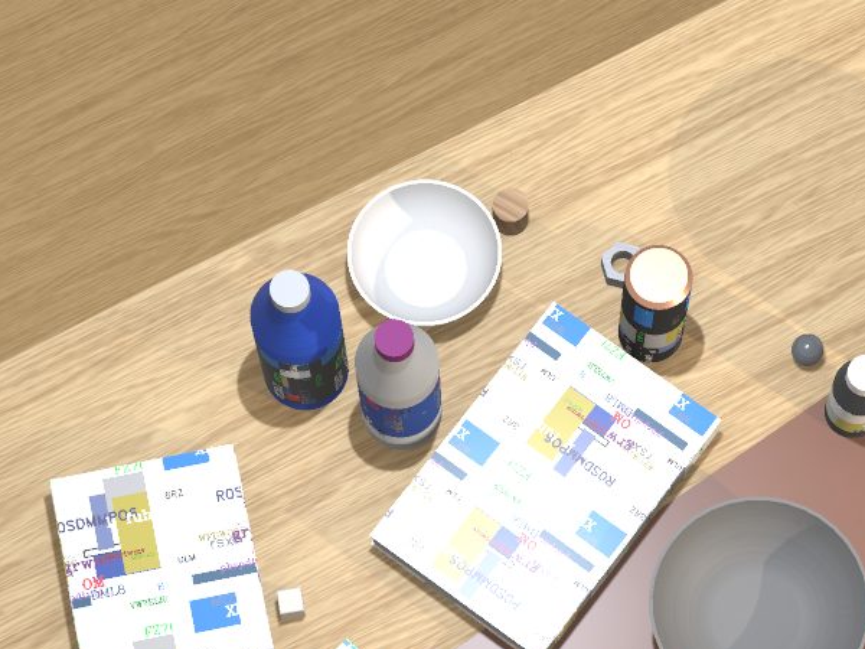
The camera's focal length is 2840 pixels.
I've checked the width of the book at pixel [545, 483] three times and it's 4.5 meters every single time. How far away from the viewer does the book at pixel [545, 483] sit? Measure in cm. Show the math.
4.5 meters can't be right, so I'll go by the picture.
True size: about 16.9 cm
Opposite edges: (463, 419), (629, 546)
Size in pixels = sqrt((629 - 463)^2 + (546 - 419)^2) = 209 px
Distance from the camera = focal length * true size / size in pixels = 2840 * 16.9 / 209 = 229.6 cm
